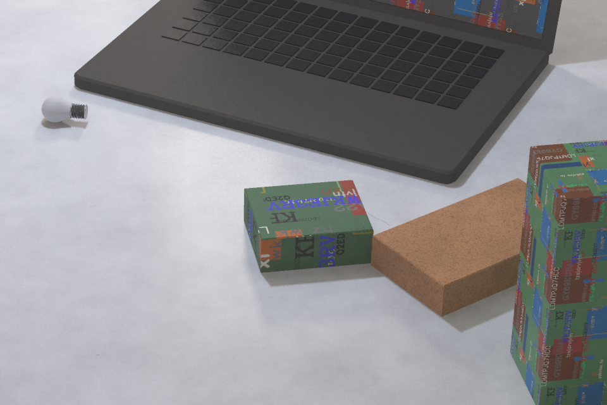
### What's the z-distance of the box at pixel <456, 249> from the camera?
Around 153 cm.

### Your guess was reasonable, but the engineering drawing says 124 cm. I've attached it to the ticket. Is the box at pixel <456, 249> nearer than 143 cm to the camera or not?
Yes.

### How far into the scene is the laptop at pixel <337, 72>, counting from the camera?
Around 144 cm.

